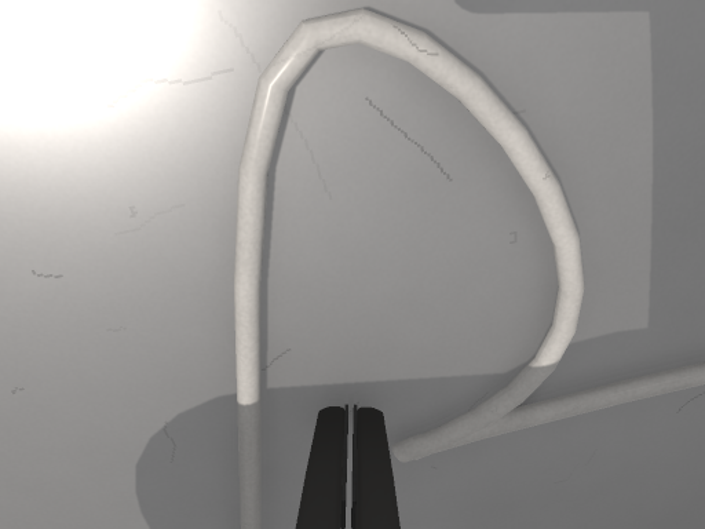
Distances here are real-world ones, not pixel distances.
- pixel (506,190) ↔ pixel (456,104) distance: 18 millimeters
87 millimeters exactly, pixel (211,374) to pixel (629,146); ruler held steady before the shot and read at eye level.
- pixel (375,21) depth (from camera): 75 millimeters
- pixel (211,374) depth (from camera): 107 millimeters
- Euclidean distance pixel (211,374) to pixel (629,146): 87 millimeters
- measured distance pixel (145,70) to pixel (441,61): 42 millimeters
